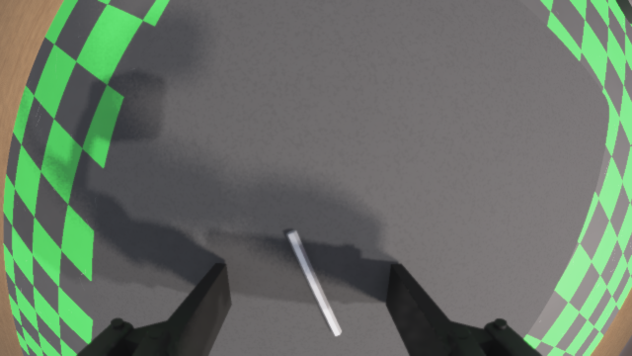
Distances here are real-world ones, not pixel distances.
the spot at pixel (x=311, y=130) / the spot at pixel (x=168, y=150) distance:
68 millimetres
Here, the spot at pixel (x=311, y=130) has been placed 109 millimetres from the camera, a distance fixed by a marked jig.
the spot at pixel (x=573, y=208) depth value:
117 millimetres
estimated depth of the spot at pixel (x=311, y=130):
109 millimetres
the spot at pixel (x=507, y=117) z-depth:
109 millimetres
